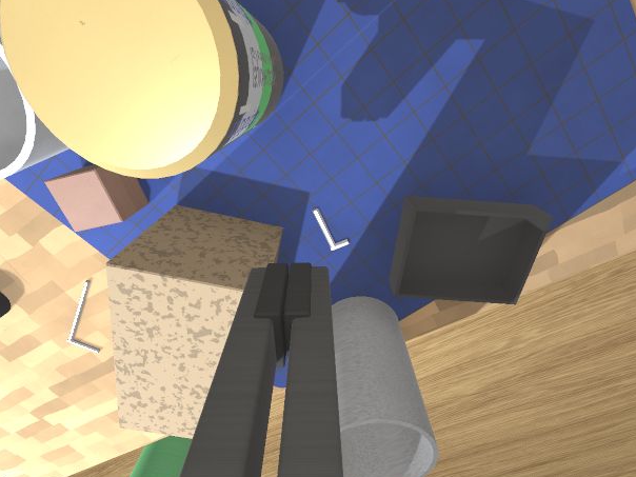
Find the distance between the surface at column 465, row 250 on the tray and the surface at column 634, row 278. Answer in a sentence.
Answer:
It comes to 1331mm.
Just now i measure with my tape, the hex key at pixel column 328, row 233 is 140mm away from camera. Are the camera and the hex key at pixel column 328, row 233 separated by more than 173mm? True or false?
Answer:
False
